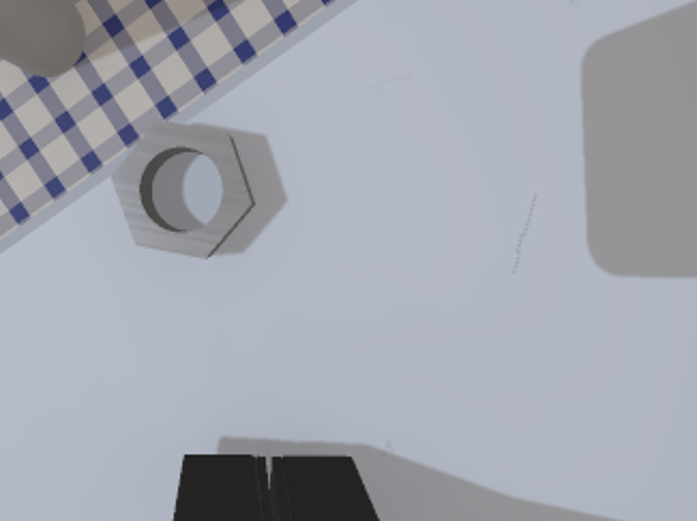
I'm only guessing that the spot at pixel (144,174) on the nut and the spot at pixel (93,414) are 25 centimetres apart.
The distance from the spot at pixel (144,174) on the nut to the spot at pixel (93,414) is 4 centimetres.
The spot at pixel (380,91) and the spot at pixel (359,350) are 3 centimetres apart.
